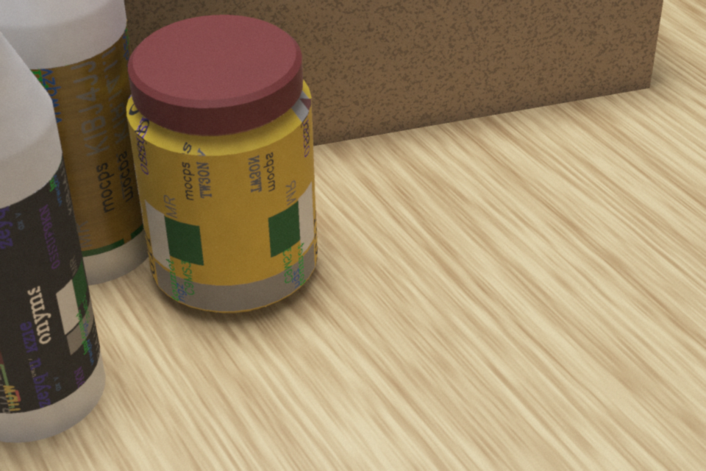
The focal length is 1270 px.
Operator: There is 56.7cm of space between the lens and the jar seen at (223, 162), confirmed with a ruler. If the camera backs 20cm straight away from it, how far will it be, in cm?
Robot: 76.7cm
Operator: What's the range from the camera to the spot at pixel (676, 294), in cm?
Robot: 64.1cm
